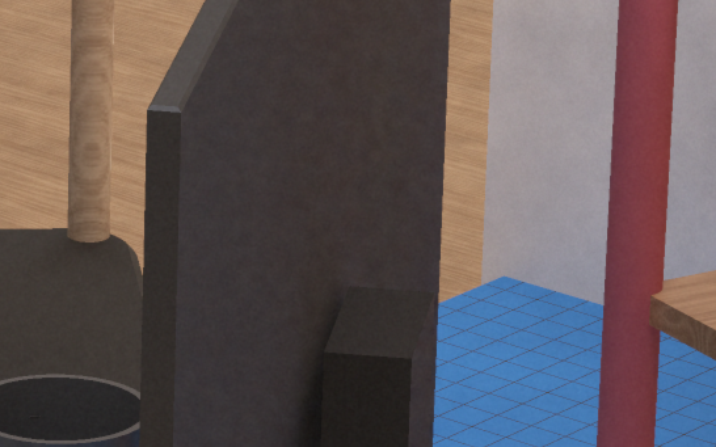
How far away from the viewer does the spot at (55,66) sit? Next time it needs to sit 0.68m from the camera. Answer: Maybe 5.65m.
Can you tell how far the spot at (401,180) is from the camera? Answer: 1.83m.
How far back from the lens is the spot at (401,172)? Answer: 1.83m from the camera.
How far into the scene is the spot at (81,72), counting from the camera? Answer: The depth is 3.79m.
